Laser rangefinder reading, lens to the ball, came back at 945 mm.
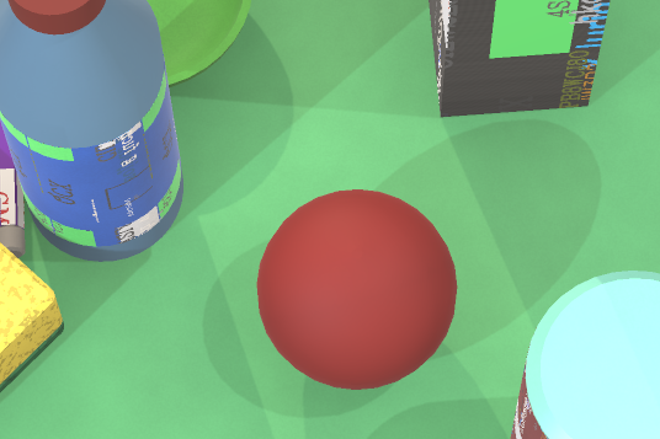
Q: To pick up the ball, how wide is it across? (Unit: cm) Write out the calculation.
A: Distance ≈ 94.5 cm (from the question)
Endpoints: (286, 359), (427, 219)
Span in pixels = √((427 - 286)² + (359 - 219)²) = 199 px
Focal length ≈ 2560 px
Actual span = distance · span in pixels / focal length = 94.5 · 199 / 2560 = 7.3 cm
